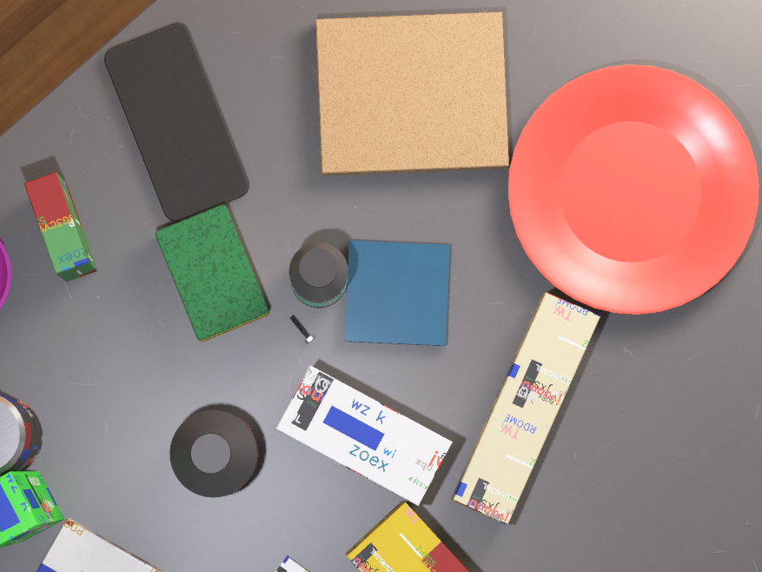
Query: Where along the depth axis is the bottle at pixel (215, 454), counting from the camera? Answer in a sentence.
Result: Seen from the camera, the bottle at pixel (215, 454) lies at a depth of 1.81m.
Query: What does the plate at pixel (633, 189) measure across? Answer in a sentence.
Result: Edge to edge, the plate at pixel (633, 189) spans 0.2m.
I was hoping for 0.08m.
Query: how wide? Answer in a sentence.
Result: The true width of the plate at pixel (633, 189) is 0.2m.
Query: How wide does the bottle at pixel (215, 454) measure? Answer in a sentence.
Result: The bottle at pixel (215, 454) measures 0.07m across.
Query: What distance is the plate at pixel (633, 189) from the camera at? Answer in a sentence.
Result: The camera sees the plate at pixel (633, 189) at a depth of 1.96m.
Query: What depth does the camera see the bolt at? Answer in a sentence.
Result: Along the camera's viewing axis, the bolt is 1.96m out.
